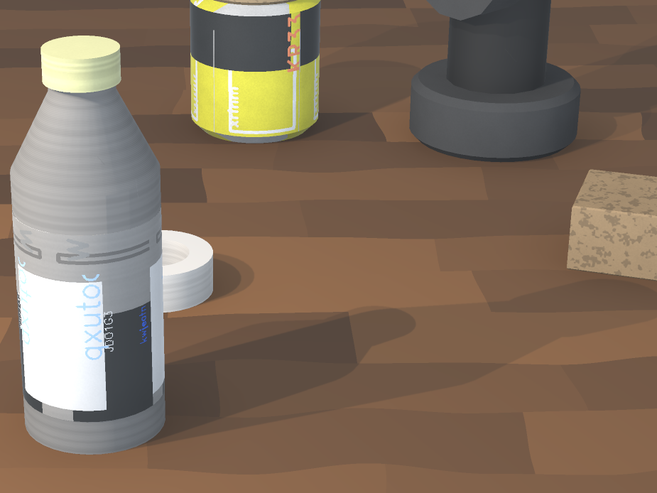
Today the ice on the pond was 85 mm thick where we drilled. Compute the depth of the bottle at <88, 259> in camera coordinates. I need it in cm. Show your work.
True size ≈ 16.7 cm
Edges: (81, 35), (92, 453)
Size in pixels = √((92 - 81)² + (453 - 35)²) = 418 px
Focal length ≈ 1770 px
Distance from the camera = focal length · true size / size in pixels = 1770 · 16.7 / 418 = 70.7 cm
